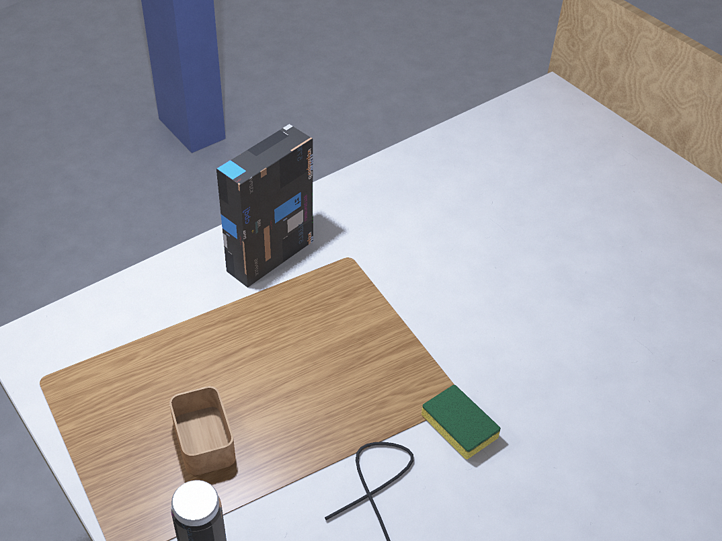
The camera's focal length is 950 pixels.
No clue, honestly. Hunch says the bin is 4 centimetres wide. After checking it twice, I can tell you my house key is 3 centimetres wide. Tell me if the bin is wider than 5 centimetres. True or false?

True

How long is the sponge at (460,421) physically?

11 centimetres

